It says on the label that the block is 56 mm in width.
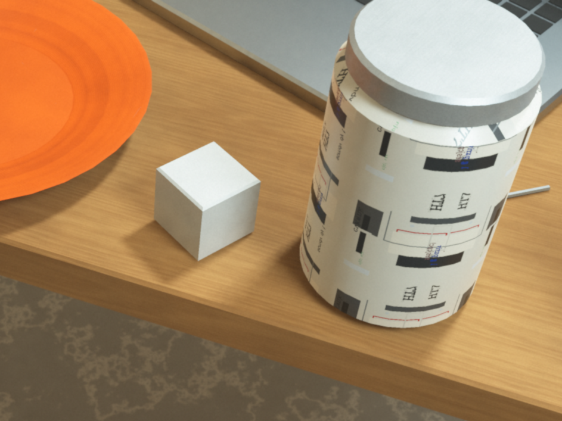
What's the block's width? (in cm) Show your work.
Actual size ≈ 5.6 cm (from the question)
No estimate is needed, so the answer is 5.6 cm.
